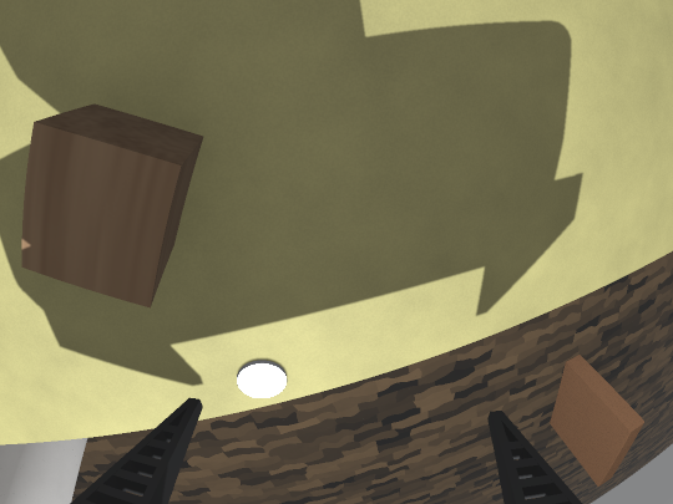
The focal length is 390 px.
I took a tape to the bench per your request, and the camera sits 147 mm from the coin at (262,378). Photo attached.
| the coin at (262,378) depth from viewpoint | 147 mm |
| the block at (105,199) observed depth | 74 mm |
